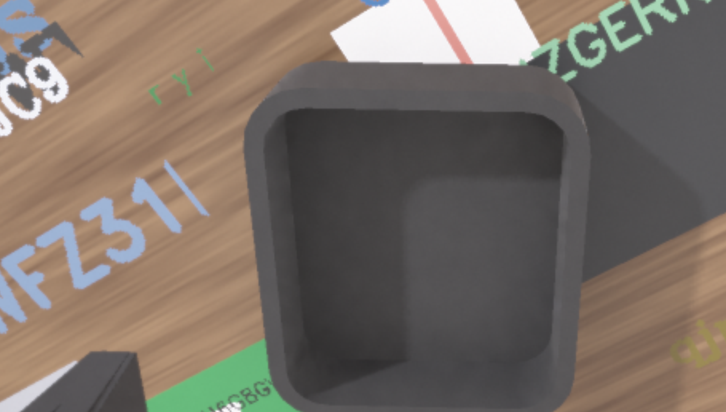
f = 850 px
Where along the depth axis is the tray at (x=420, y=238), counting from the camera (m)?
Depth: 0.266 m.

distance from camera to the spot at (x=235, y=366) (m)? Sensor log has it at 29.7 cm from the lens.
The camera is 0.297 m from the spot at (x=235, y=366).

